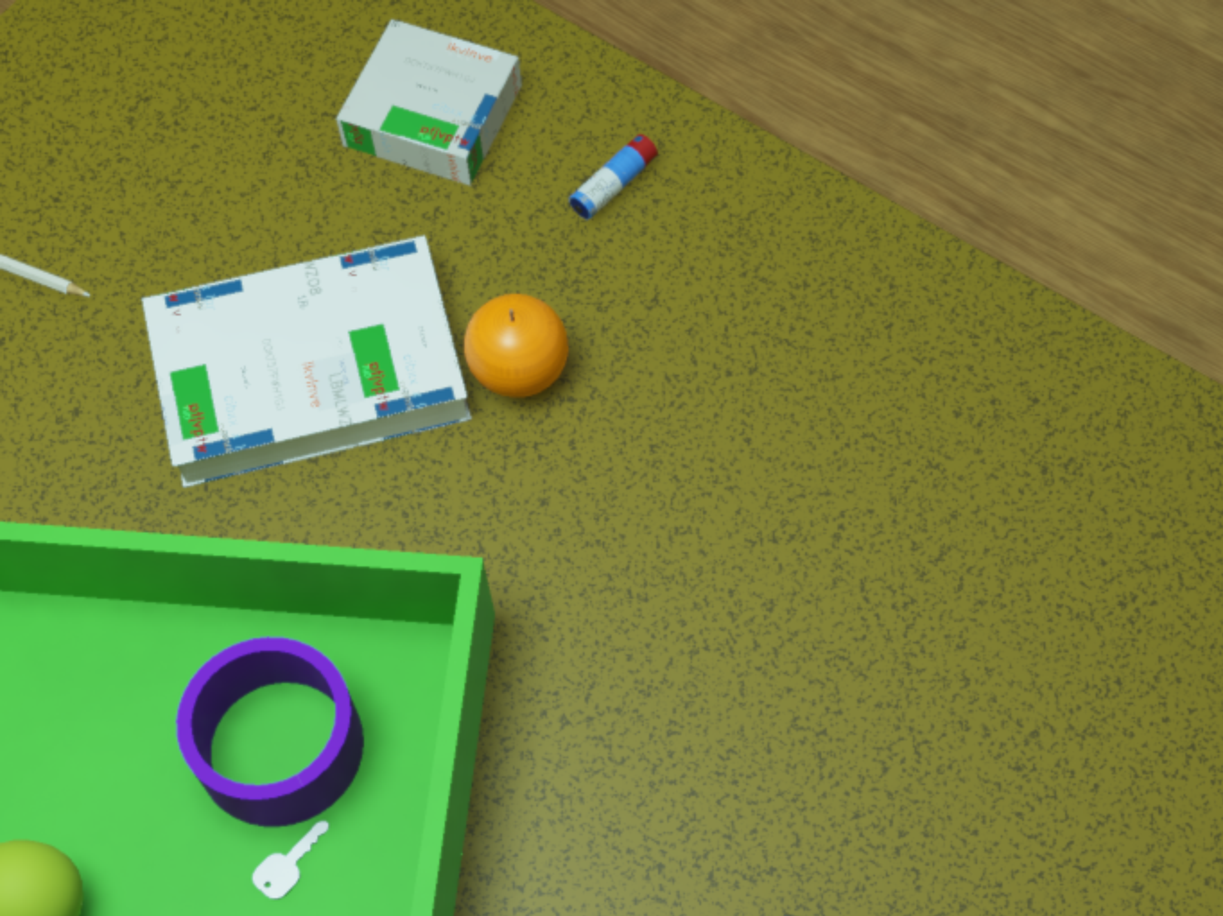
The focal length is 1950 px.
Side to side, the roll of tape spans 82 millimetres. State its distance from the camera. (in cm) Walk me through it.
Real size = 8.2 cm (as stated)
Opposite edges: (192, 771), (348, 693)
Size in pixels = √((348 - 192)² + (771 - 693)²) = 174 px
Distance from the camera = focal length · real size / size in pixels = 1950 · 8.2 / 174 = 91.9 cm
